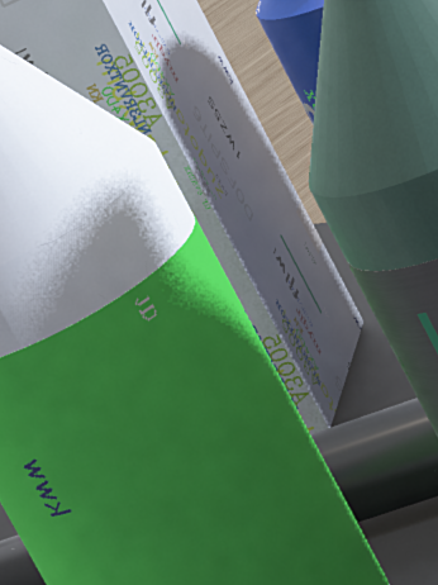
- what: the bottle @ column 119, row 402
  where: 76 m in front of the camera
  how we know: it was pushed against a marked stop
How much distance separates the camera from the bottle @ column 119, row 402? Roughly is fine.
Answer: Roughly 76 centimetres. The 76 m figure must have the wrong number or unit.
